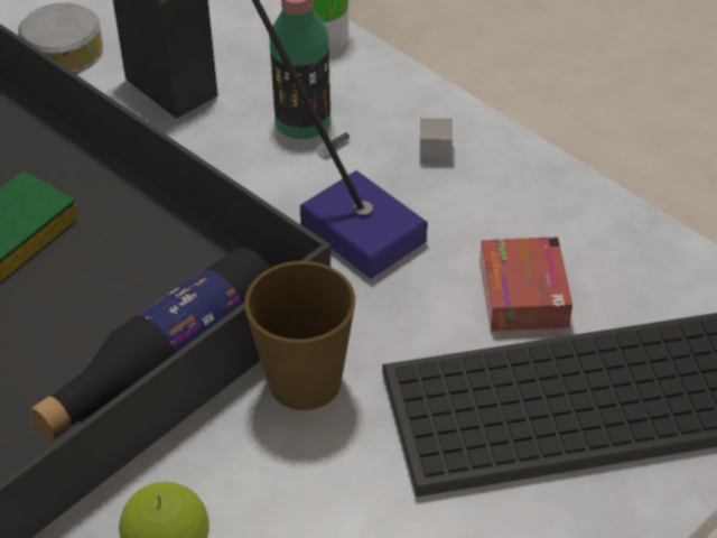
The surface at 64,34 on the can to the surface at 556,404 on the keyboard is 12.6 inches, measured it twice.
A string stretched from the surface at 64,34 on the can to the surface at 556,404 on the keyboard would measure 12.6 inches.
